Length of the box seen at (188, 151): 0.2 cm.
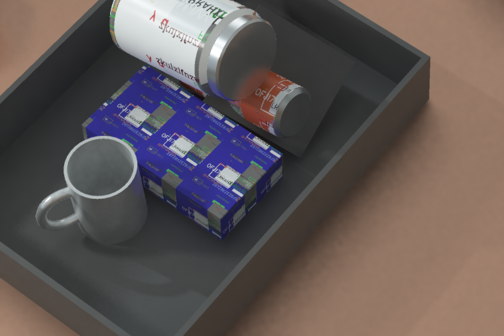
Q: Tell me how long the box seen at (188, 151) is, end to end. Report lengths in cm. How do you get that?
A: 0.2 cm can't be right, so I'll go by the picture.
Depth ≈ 177.9 cm
Endpoints: (108, 99), (258, 201)
Apparent span = √((258 - 108)² + (201 - 99)²) = 181 px
Focal length ≈ 1860 px
Physical span = depth · apparent span / focal length = 177.9 · 181 / 1860 = 17.3 cm
